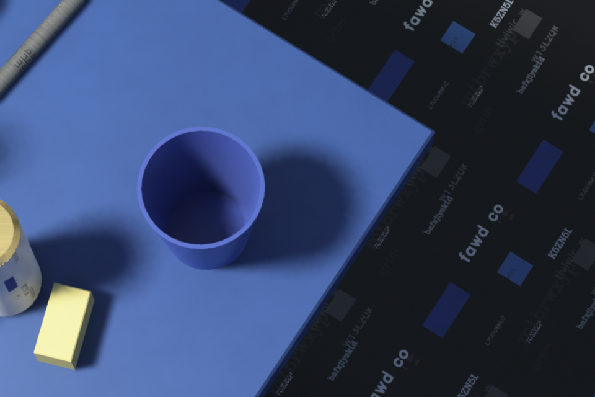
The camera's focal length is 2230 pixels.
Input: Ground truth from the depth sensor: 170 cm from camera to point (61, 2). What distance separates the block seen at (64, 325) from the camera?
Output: 161 cm
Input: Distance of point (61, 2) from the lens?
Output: 170 cm
